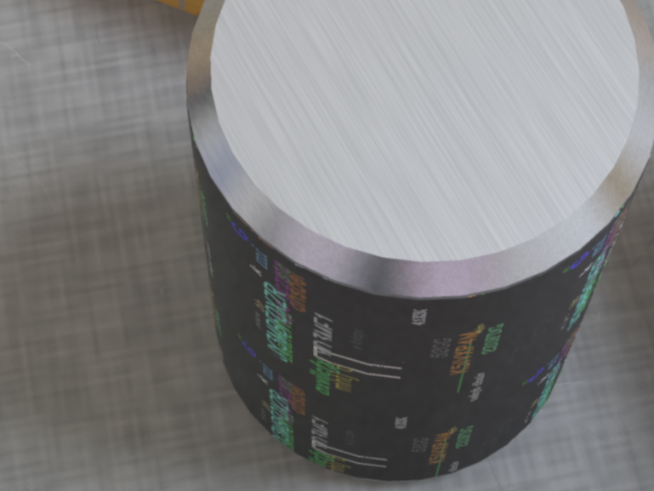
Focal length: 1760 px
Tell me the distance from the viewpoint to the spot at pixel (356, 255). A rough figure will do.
0.26m

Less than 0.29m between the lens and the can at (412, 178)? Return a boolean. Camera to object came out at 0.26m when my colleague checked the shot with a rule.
true

